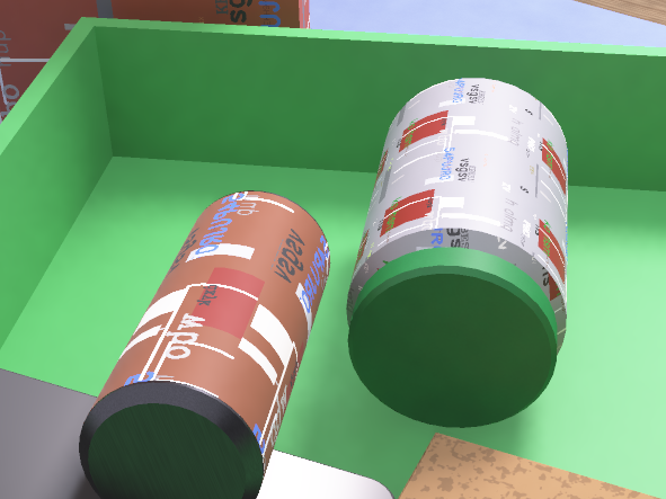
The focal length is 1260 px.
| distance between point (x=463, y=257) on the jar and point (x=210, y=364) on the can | 11.3 cm |
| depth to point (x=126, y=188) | 61.8 cm |
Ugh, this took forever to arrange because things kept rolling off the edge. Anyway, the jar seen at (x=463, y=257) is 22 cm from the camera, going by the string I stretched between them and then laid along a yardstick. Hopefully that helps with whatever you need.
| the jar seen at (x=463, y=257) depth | 22 cm |
